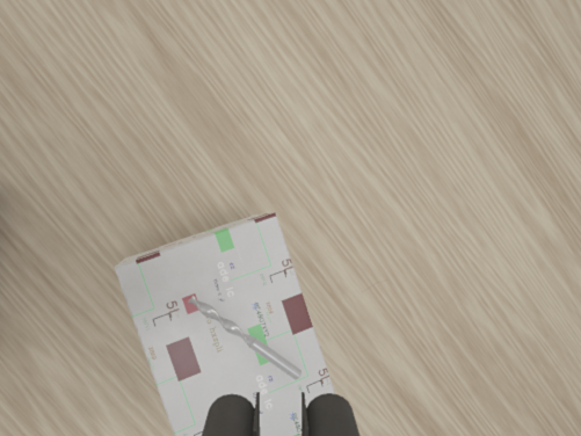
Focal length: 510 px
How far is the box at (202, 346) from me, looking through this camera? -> approximately 25.4 centimeters
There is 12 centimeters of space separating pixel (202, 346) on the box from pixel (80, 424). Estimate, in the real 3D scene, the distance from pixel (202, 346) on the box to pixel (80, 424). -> 12 centimeters
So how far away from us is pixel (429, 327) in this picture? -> approximately 37.6 centimeters
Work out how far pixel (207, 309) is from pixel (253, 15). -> approximately 20.6 centimeters
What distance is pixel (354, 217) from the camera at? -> approximately 36.3 centimeters
